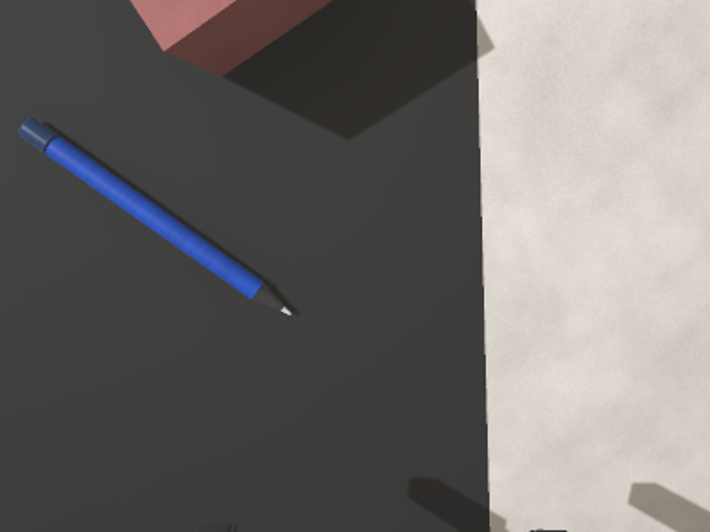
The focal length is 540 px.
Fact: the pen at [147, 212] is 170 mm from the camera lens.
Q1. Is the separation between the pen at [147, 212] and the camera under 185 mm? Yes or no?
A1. Yes

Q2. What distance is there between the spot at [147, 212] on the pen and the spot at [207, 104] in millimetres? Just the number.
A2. 38

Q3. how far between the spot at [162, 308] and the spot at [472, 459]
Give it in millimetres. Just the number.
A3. 122

